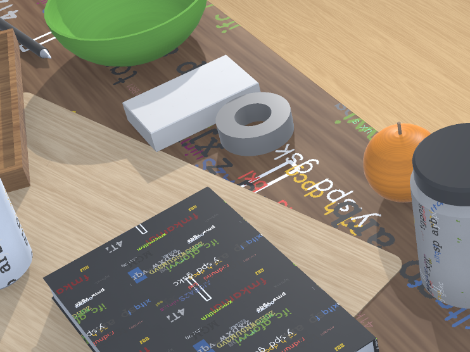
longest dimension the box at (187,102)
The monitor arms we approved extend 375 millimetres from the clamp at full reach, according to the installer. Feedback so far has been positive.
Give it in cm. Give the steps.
Distance from the camera ≈ 93.7 cm
Endpoints: (135, 129), (249, 75)
Span in the image = √((249 − 135)² + (129 − 75)²) = 126 px
Focal length ≈ 1070 px
True span = distance from the camera × span in the image / focal length = 93.7 × 126 / 1070 = 11.0 cm
